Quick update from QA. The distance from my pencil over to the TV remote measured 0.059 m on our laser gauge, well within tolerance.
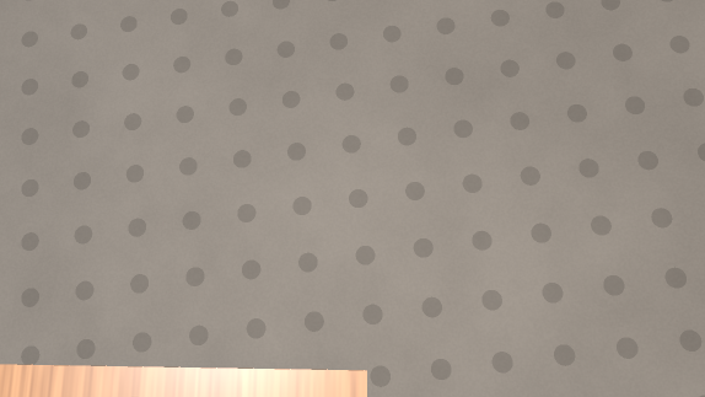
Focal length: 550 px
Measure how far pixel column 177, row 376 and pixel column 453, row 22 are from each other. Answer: around 0.148 m
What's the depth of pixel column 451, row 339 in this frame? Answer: around 0.17 m
